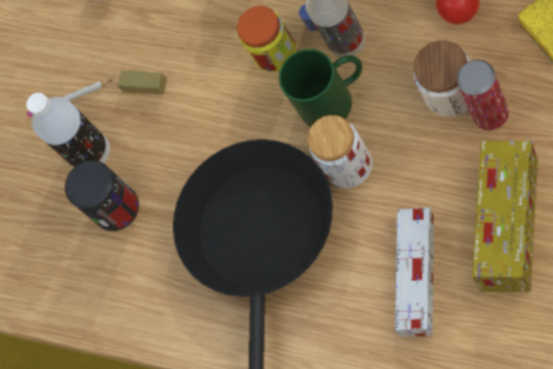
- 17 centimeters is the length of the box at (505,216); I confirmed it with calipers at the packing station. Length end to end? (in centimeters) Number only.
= 17
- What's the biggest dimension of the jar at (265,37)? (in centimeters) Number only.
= 8
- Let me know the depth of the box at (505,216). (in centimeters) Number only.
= 172
